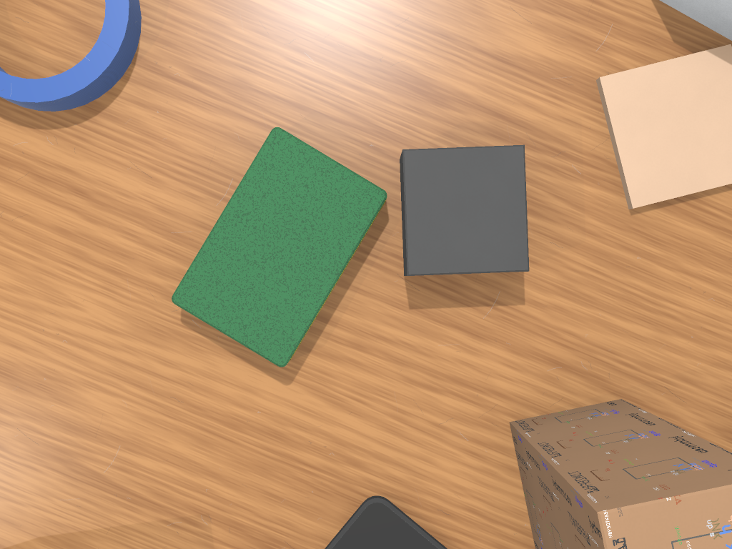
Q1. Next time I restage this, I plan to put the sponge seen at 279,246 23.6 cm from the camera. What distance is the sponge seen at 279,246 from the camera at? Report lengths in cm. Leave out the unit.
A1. 43.4

